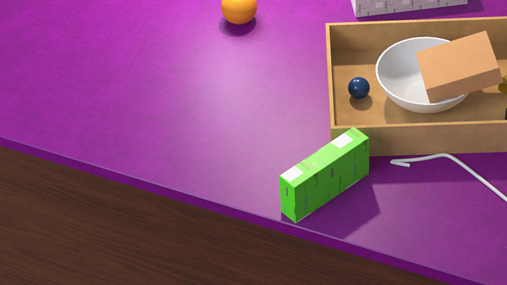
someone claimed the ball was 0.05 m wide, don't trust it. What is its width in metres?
0.04 m
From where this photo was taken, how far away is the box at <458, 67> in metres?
2.48 m
